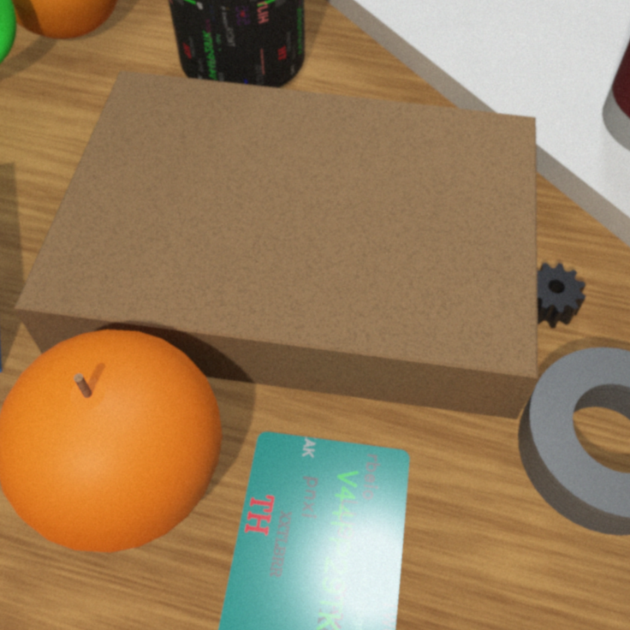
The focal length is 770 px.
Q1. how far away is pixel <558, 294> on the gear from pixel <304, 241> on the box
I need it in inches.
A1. Around 3.9 inches.

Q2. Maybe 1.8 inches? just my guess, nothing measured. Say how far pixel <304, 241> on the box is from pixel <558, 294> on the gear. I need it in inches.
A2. That's roughly 3.9 inches.

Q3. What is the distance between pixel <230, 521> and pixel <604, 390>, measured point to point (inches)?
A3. Roughly 5.4 inches.

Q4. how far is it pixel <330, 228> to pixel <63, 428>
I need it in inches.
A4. It comes to 4.7 inches.

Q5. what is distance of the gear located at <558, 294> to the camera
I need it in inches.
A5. The camera is 11.6 inches from the gear located at <558, 294>.

